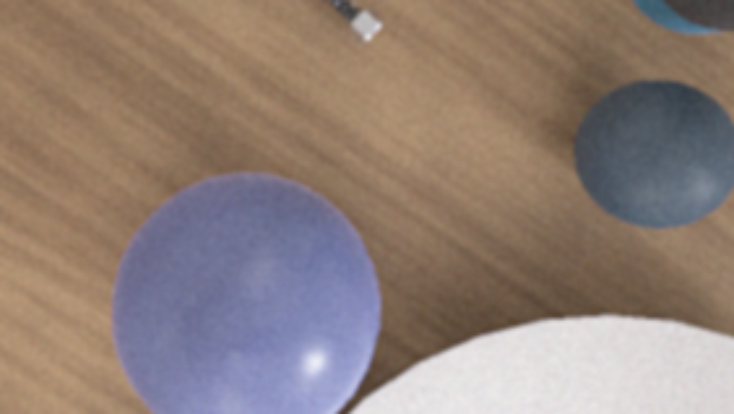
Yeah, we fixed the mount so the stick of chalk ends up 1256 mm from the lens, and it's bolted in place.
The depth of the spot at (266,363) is 146 mm.
